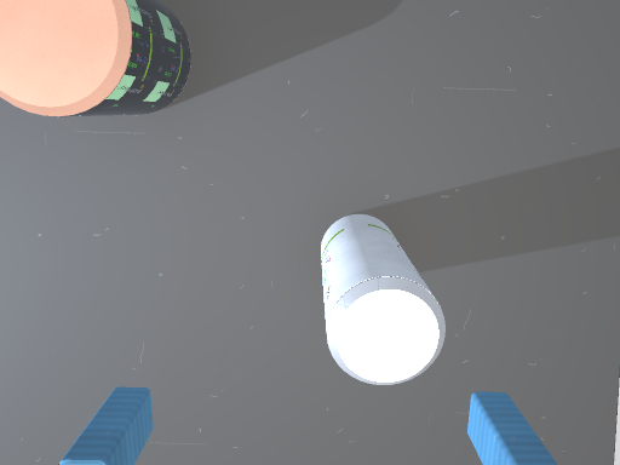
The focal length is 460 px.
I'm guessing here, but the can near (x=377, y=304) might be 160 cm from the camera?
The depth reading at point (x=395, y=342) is 20.3 cm.
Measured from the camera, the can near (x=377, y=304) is 19.9 cm away.
